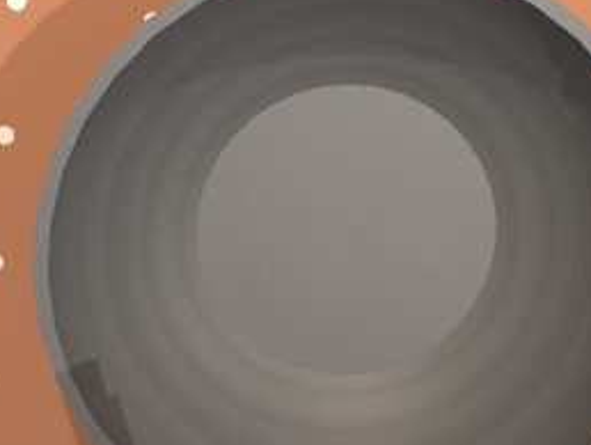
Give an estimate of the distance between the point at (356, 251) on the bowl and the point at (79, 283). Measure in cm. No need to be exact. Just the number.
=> 6
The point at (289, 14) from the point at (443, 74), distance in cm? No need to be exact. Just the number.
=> 4
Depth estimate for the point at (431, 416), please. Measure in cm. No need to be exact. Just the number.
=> 23
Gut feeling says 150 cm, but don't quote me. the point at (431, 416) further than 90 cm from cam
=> no
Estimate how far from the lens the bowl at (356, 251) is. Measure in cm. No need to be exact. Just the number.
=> 23
